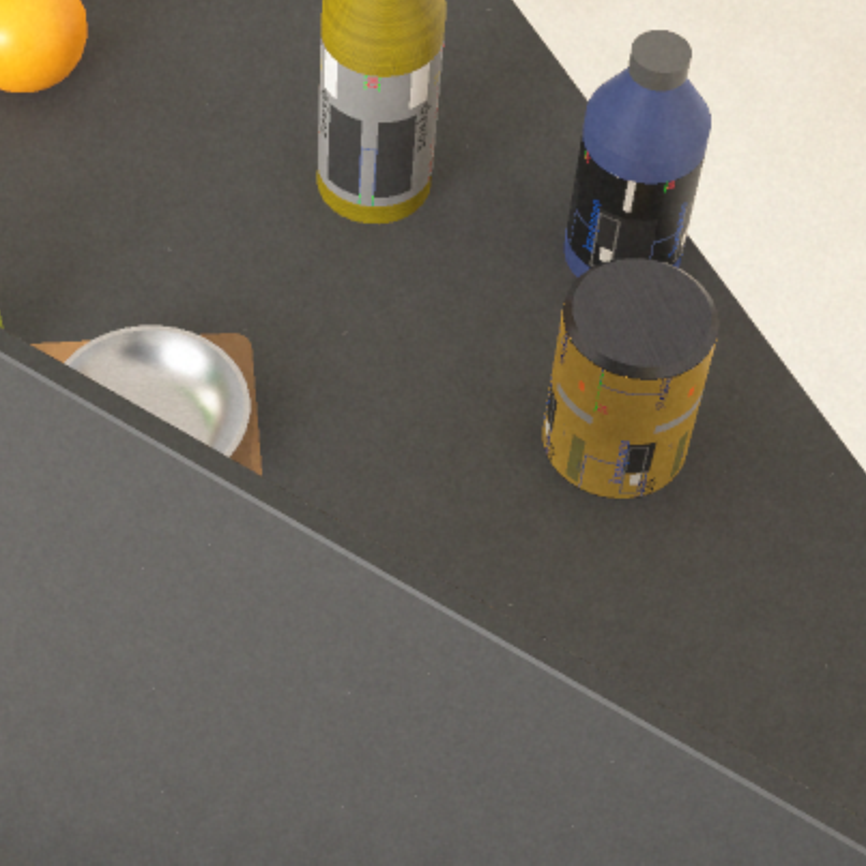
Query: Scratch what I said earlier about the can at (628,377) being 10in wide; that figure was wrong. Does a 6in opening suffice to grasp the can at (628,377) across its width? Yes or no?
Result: yes
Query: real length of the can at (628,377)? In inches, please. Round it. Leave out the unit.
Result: 5
